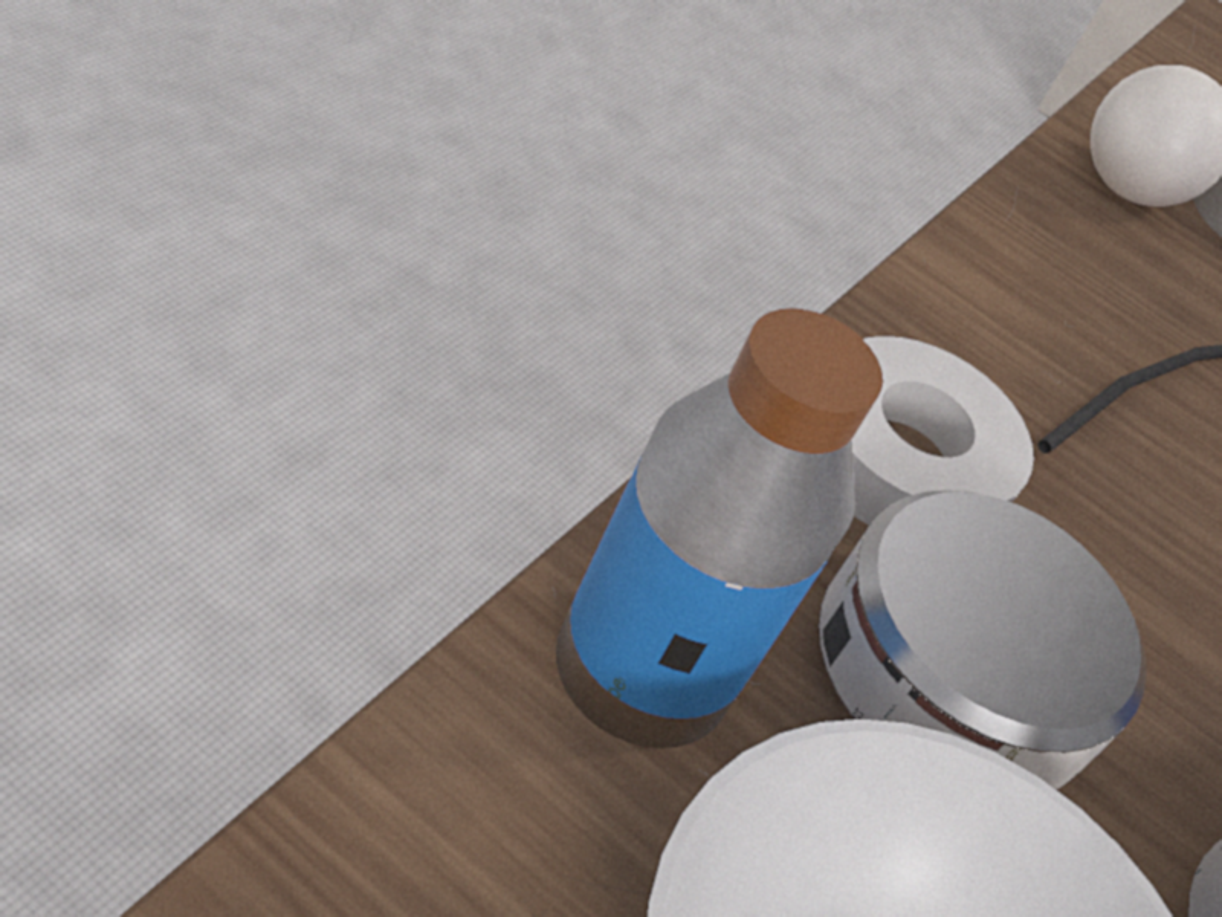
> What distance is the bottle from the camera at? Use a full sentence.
The z-distance from the camera to the bottle is 317 millimetres.
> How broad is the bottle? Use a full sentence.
The bottle measures 47 millimetres across.
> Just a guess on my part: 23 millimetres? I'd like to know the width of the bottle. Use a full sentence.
Measured across, the bottle comes to 47 millimetres.
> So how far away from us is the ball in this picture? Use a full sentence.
In camera coordinates, the ball has a depth of 585 millimetres.
